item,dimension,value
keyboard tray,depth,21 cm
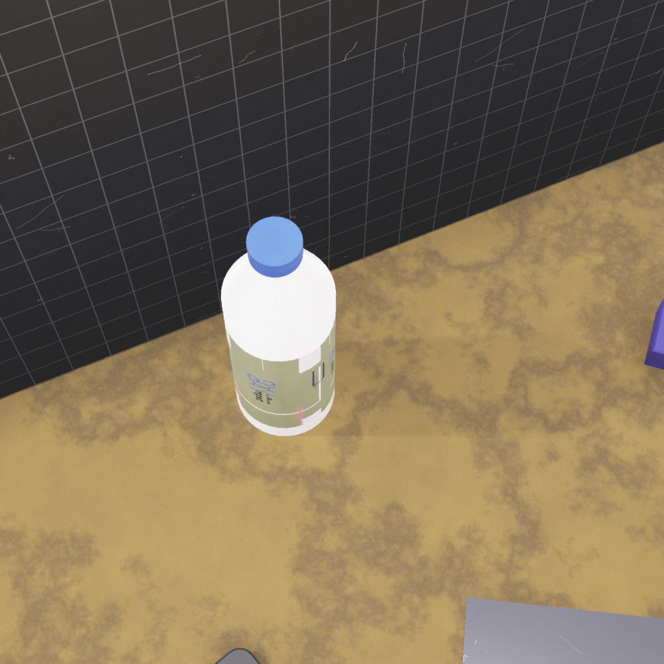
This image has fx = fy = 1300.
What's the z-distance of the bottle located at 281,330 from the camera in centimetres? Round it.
72 cm
